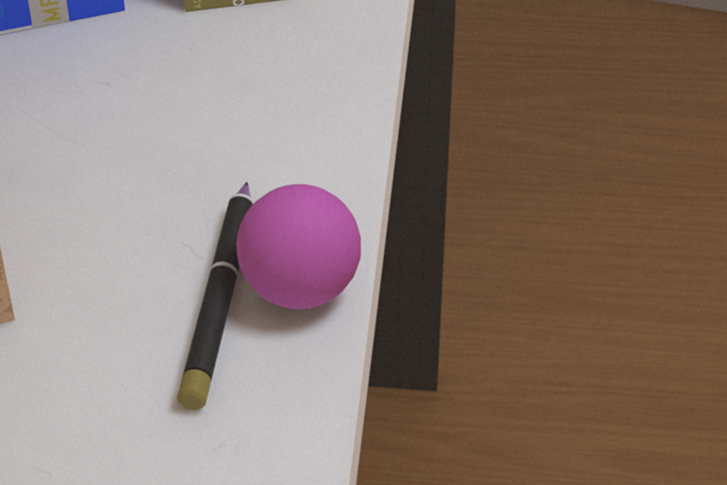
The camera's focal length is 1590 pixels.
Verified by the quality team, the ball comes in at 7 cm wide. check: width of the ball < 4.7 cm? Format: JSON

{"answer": false}

